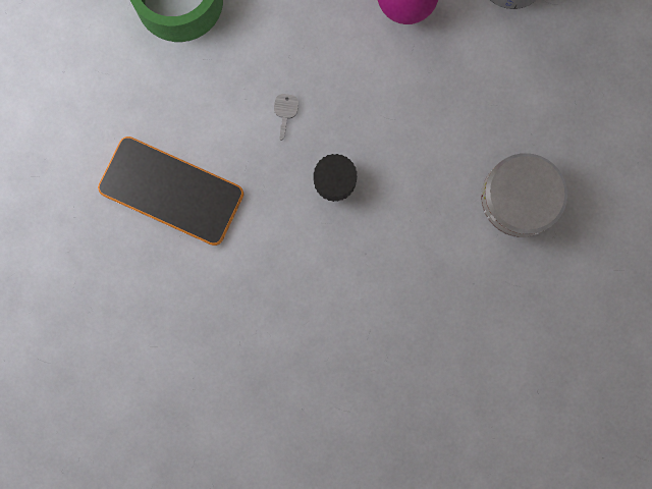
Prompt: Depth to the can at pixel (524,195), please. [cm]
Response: 90.6 centimeters.

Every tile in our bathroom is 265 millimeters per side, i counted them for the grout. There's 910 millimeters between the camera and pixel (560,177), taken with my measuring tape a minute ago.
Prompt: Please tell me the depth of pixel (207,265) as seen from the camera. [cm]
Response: 93.1 centimeters.

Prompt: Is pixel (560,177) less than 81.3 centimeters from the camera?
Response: No.

